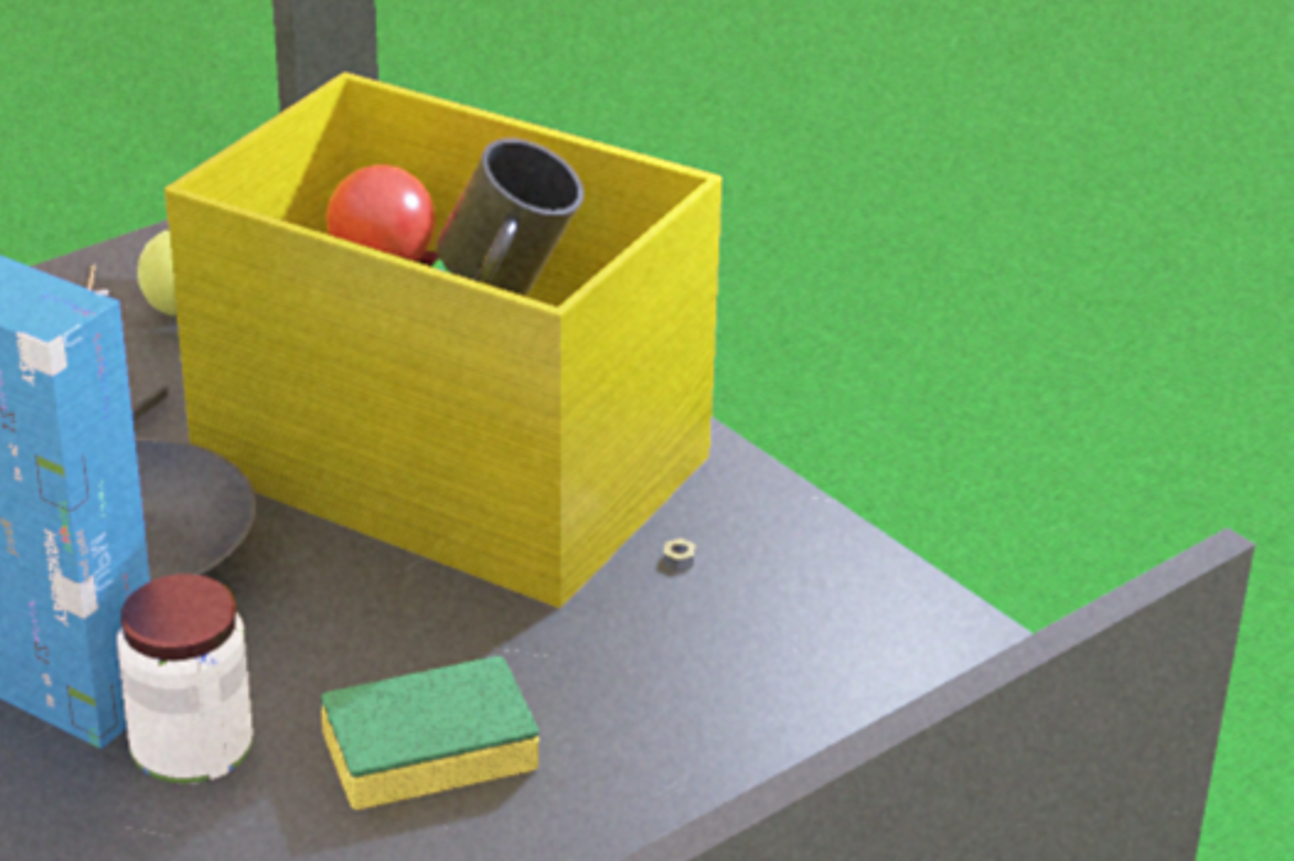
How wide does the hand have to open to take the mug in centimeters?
7
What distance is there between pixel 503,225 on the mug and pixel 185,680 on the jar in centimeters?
36
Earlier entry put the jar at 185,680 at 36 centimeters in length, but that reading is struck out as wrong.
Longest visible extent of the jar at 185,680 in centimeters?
12
